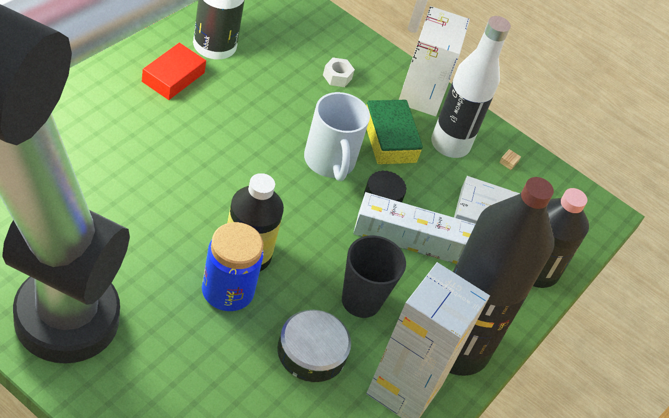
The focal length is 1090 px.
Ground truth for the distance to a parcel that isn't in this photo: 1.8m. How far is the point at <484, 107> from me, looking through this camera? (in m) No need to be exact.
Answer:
Roughly 1.5m.
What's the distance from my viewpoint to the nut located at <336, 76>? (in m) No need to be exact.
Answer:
That's 1.6m.
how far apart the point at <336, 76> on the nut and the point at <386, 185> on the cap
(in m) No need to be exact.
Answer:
Close to 0.2m.
